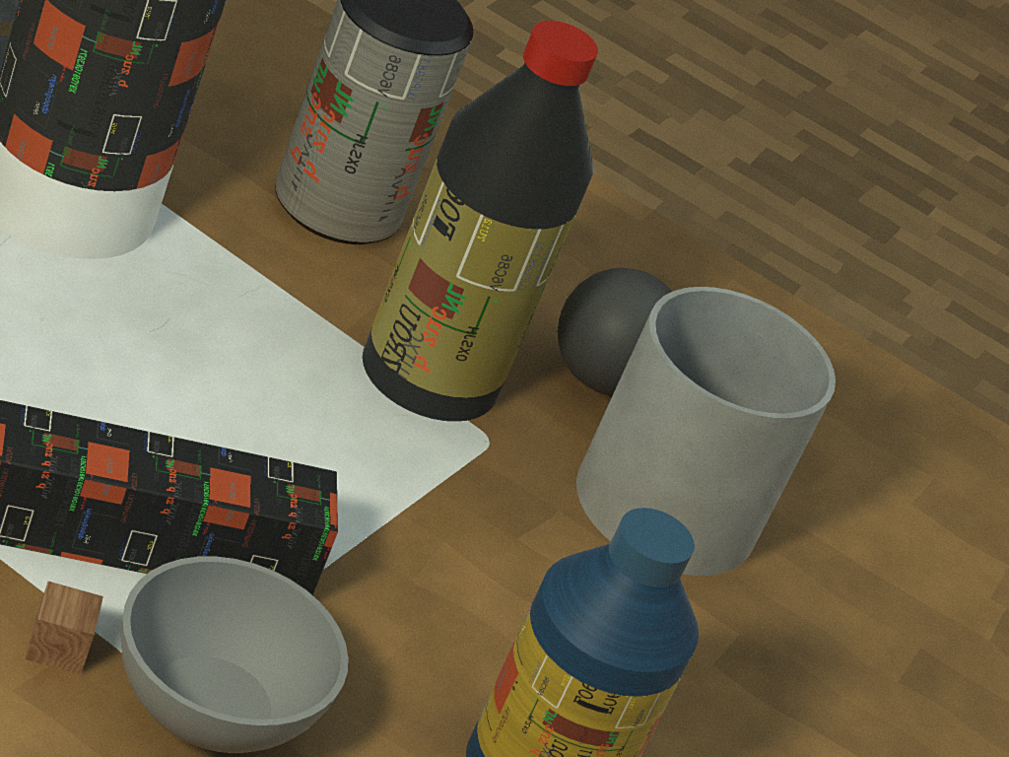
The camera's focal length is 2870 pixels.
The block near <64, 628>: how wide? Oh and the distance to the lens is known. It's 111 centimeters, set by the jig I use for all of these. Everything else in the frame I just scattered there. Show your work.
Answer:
Depth ≈ 111.0 cm (your figure)
Endpoints: (35, 619), (93, 635)
Apparent size = √((93 − 35)² + (635 − 619)²) = 60 px
Physical size = depth × apparent size / focal length = 111.0 × 60 / 2870 = 2.3 cm
